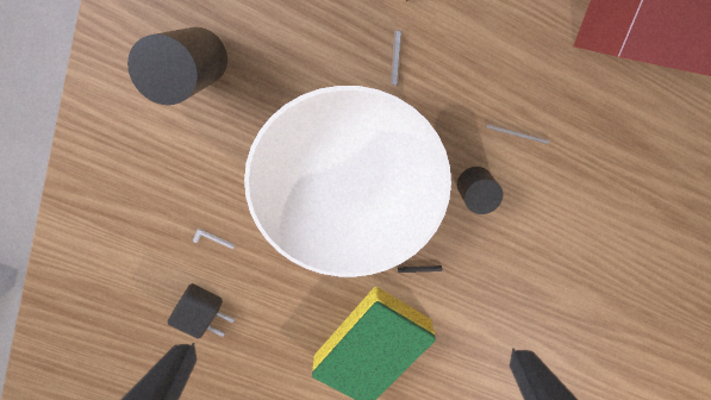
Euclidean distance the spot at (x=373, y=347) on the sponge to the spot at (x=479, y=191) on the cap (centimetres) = 16.5
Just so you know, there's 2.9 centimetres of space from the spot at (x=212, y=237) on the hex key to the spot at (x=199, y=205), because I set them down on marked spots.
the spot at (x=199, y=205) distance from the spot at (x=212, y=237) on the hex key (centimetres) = 2.9
